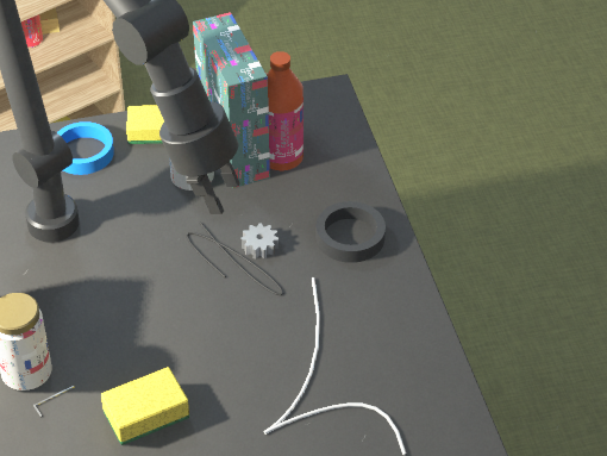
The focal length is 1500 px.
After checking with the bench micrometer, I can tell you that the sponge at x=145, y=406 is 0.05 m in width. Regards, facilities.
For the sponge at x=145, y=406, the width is 0.05 m.
